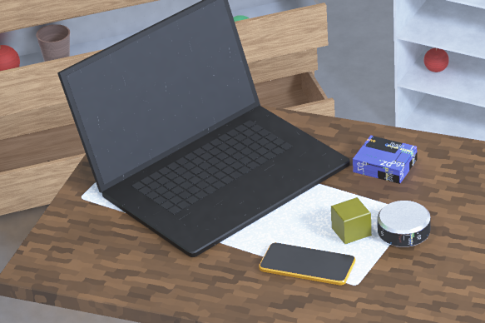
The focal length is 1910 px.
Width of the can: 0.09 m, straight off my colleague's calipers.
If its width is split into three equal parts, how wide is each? 0.03 m
